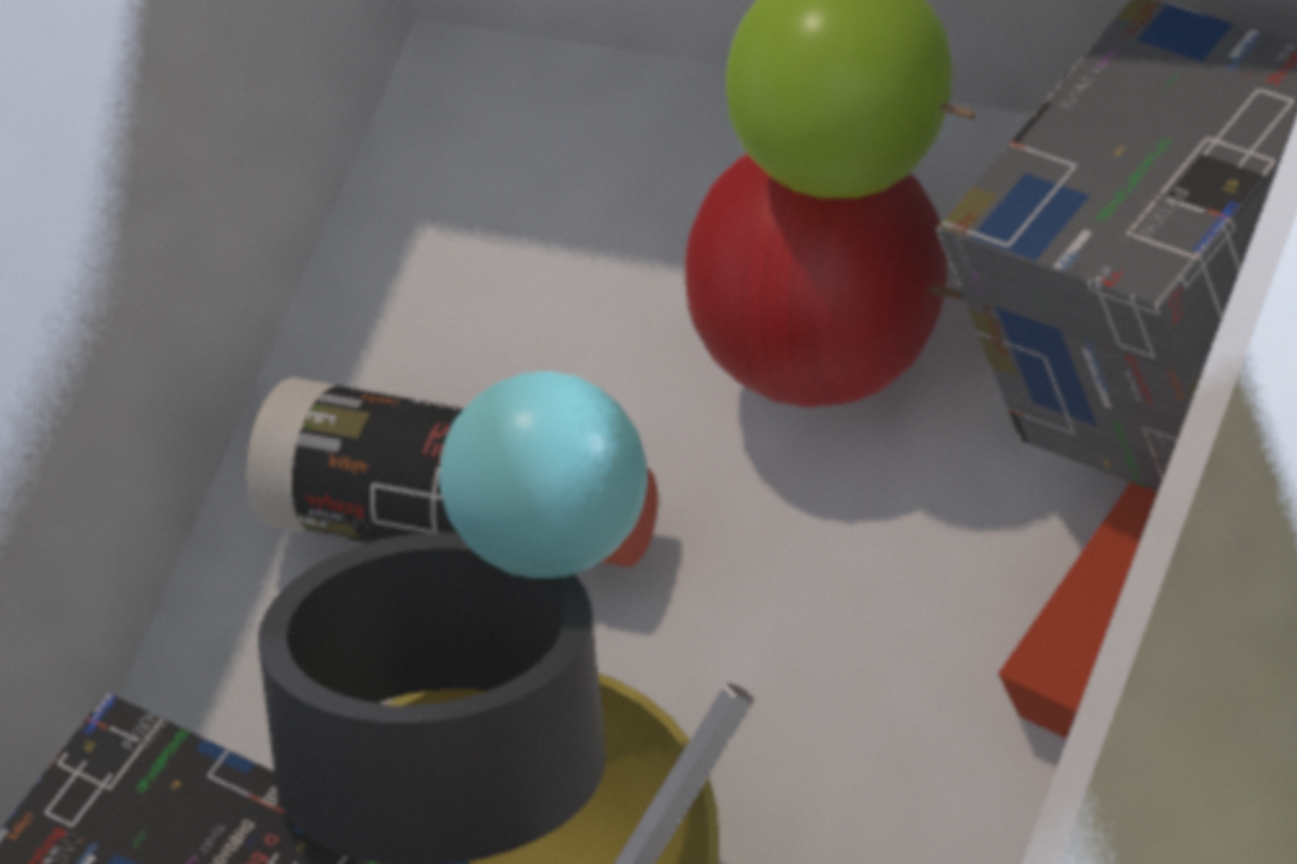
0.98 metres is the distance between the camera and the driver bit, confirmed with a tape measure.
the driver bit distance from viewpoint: 0.98 metres
